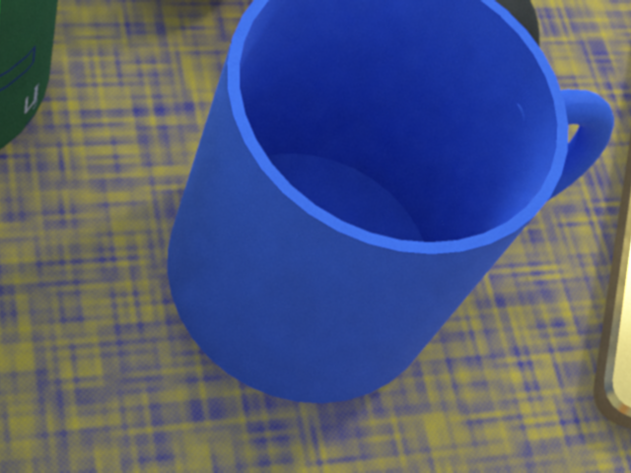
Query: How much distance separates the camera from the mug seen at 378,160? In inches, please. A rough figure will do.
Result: Estimated at 16 inches.
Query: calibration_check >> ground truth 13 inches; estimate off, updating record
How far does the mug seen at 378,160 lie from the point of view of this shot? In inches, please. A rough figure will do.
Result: According to the information above, 13 inches.
